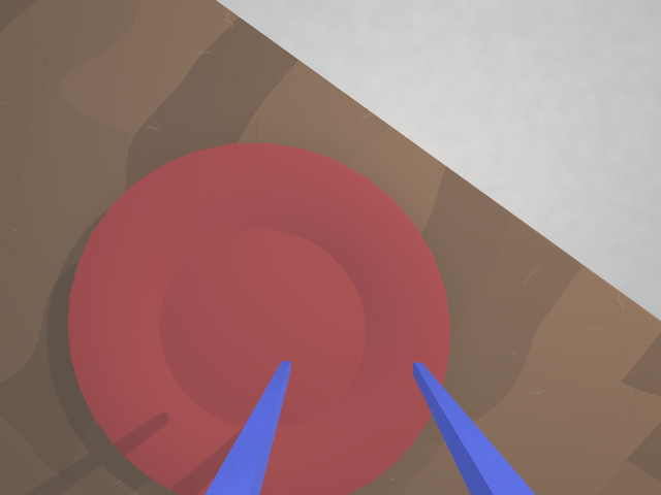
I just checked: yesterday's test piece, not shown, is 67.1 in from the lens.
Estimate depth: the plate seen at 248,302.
~7.5 in.
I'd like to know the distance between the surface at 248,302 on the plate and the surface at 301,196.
~3.1 in.
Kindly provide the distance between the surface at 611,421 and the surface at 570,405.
~1.2 in.
